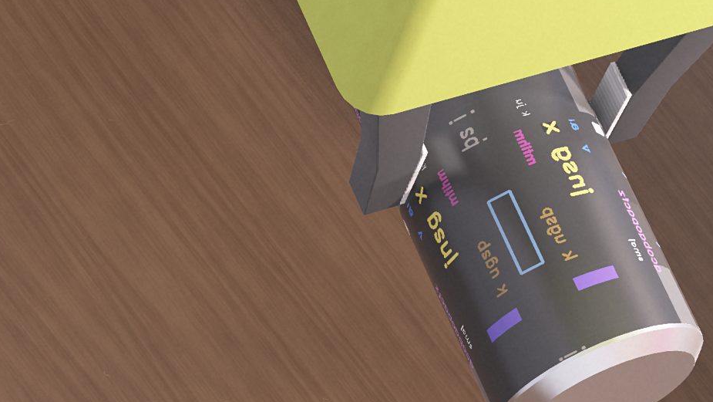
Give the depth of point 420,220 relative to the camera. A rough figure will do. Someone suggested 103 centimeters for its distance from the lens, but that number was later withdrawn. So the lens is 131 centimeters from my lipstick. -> 79 centimeters
